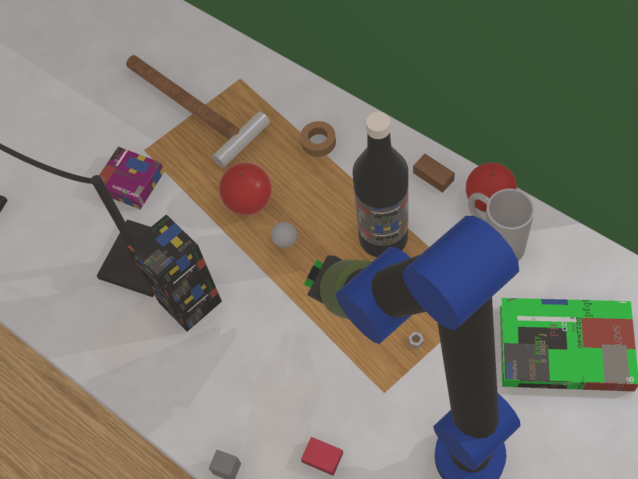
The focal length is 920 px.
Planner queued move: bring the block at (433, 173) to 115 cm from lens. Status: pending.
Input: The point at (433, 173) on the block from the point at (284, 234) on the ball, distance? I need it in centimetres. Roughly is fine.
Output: 25 cm
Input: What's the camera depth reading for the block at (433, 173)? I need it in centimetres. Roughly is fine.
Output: 143 cm
